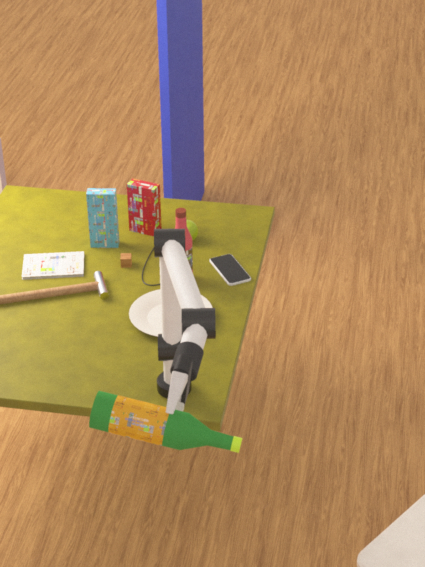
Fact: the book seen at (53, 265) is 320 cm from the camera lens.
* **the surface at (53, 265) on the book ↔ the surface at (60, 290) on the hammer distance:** 15 cm
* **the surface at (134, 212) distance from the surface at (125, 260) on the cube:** 20 cm
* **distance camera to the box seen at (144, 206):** 330 cm
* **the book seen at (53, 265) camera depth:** 320 cm
